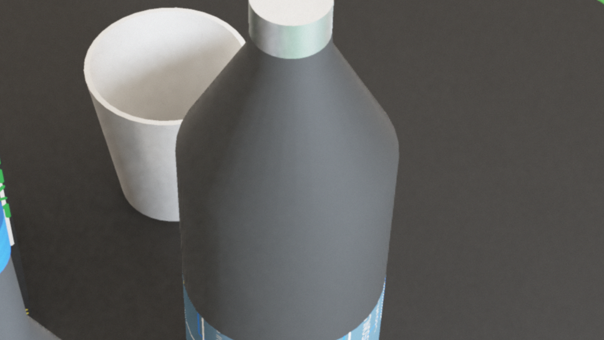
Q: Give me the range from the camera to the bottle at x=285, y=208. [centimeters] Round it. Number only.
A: 53
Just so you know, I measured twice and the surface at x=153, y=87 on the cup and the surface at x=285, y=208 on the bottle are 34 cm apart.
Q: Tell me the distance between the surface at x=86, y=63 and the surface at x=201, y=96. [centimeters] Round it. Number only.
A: 25
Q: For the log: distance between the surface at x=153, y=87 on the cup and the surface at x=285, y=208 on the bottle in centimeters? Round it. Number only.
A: 34
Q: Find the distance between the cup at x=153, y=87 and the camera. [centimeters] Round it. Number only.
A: 87
